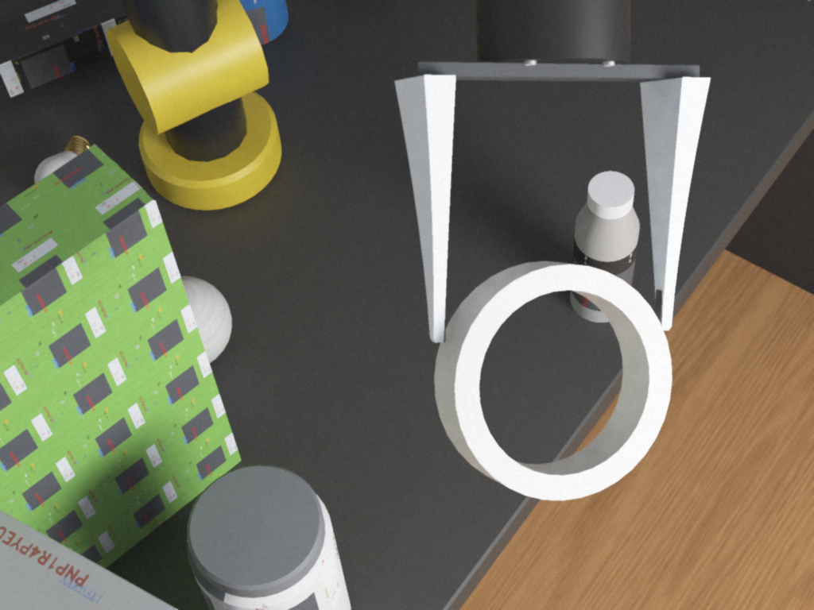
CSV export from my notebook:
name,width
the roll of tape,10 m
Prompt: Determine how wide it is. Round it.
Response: 10 m can't be right. It looks like about 10 cm.

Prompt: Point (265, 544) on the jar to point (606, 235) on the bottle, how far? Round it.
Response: 32 cm

